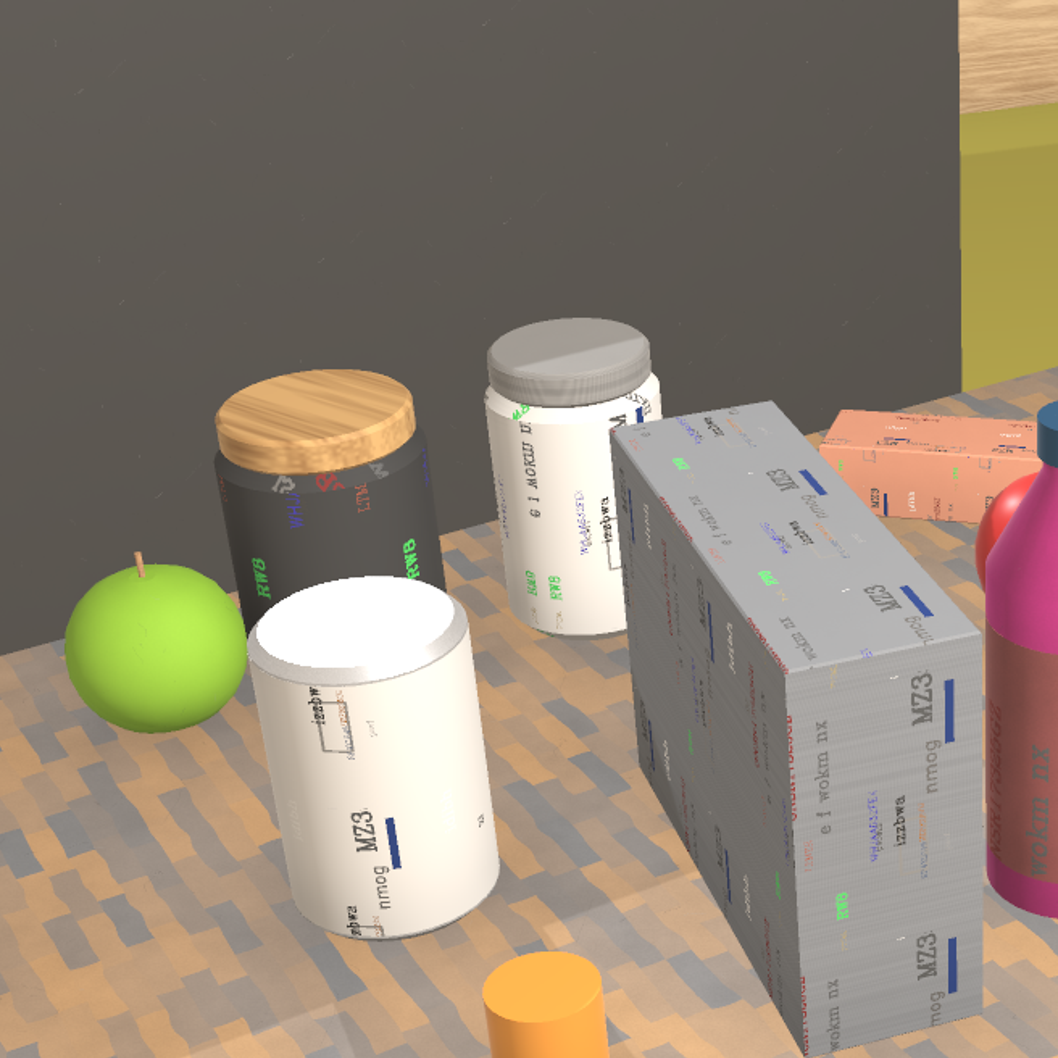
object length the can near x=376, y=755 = 5 inches
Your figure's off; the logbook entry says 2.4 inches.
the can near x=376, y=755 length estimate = 2.4 inches
